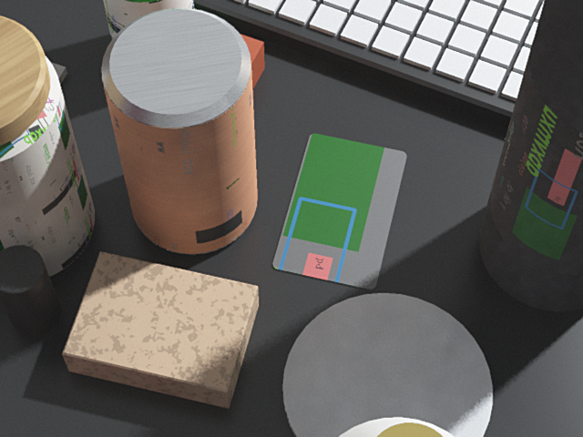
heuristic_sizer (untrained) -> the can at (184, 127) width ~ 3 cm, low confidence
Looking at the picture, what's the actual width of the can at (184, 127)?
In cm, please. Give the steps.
Distance ≈ 54.4 cm
Opposite edges: (114, 134), (253, 128)
Span in pixels = √((253 - 114)² + (134 - 128)²) = 139 px
Focal length ≈ 1190 px
True span = distance · span in pixels / focal length = 54.4 · 139 / 1190 = 6.4 cm
